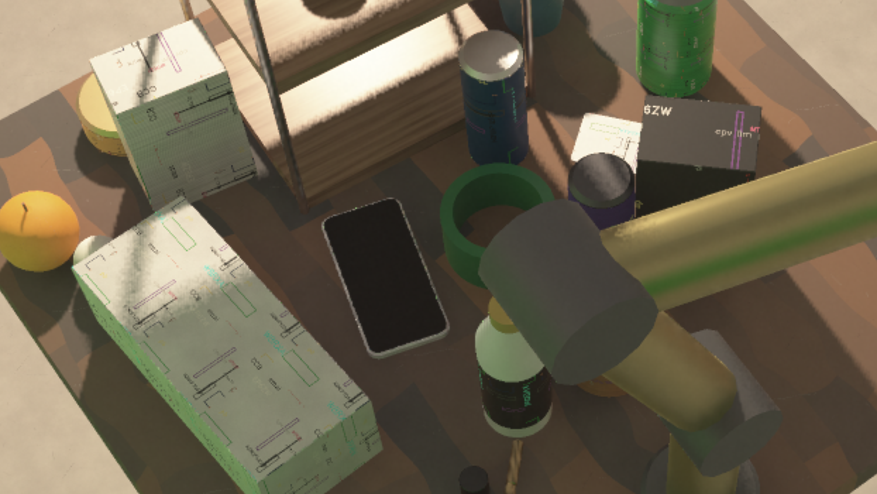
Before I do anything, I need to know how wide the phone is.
Probably around 0.07 meters.

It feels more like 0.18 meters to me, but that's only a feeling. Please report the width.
Somewhere near 0.07 meters.

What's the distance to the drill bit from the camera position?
Depth: 1.36 meters.

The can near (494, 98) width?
0.05 meters, roughly.

